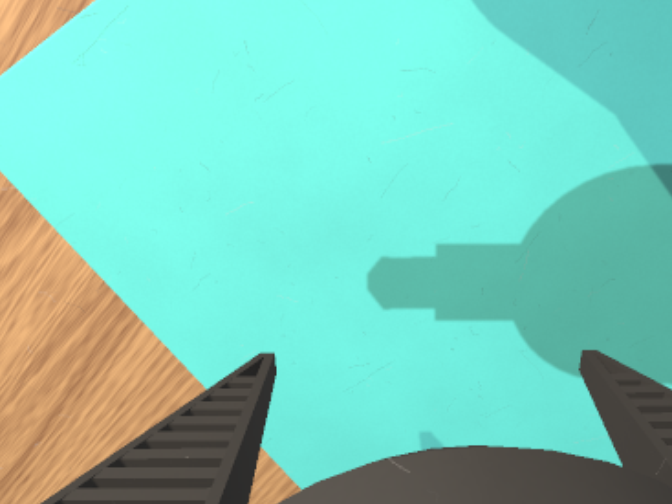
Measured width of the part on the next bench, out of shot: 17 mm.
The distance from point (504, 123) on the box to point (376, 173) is 33 mm.
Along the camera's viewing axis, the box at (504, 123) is 119 mm out.
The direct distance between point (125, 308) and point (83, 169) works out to 71 mm.
